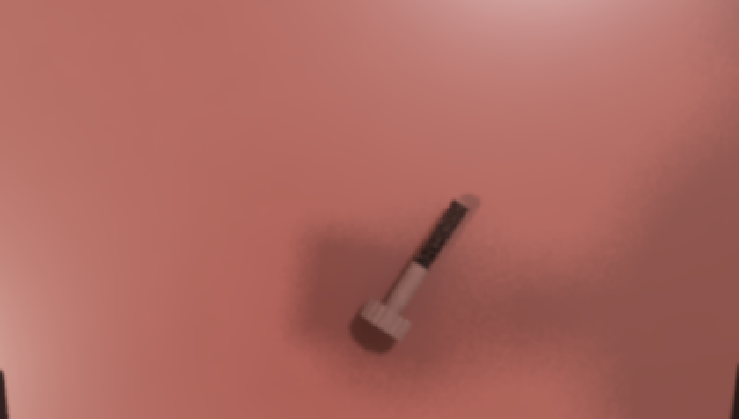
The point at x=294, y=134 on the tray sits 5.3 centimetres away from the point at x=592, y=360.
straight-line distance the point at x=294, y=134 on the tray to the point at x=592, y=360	5.3 centimetres
